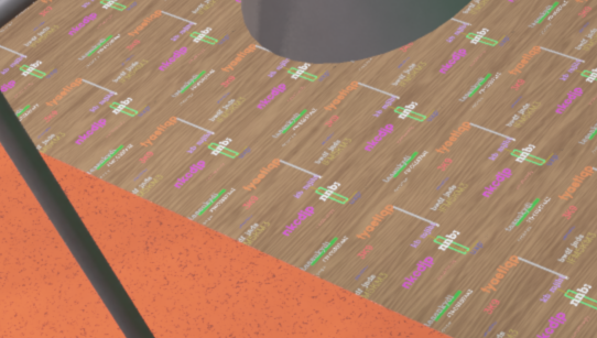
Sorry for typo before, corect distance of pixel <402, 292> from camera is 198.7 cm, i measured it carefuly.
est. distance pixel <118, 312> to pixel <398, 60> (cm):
163.1
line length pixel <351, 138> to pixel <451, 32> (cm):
26.6
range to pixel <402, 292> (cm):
198.7
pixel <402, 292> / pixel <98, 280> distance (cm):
129.4
